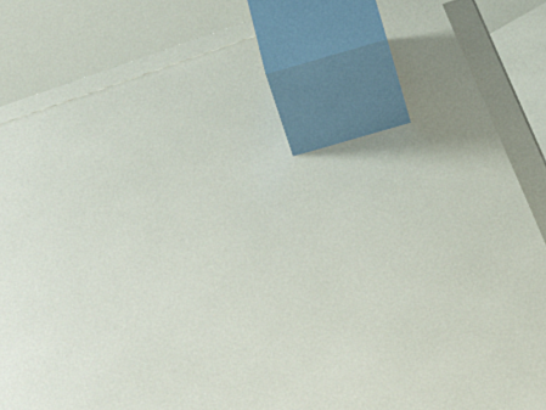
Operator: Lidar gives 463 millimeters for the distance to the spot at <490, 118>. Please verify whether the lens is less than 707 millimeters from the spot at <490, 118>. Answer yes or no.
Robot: yes
